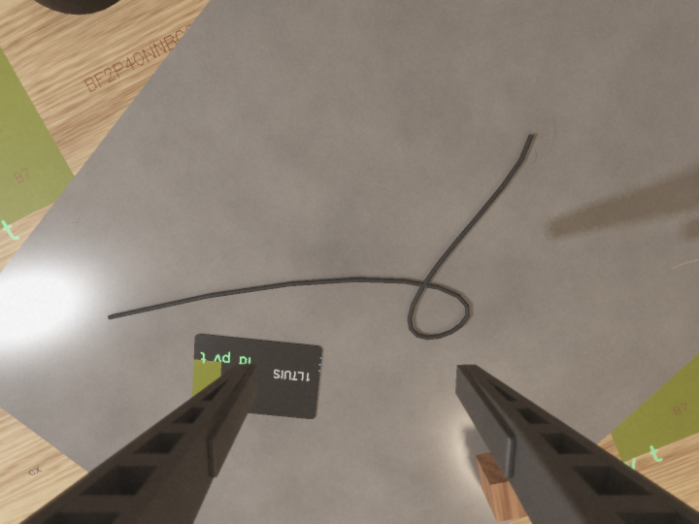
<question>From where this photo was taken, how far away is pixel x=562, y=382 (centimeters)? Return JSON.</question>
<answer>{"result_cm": 24.7}</answer>
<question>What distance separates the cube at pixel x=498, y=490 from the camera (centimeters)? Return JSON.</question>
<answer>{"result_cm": 22.9}</answer>
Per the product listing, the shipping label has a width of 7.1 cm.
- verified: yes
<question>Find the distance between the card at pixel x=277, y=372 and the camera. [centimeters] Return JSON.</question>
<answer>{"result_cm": 24.5}</answer>
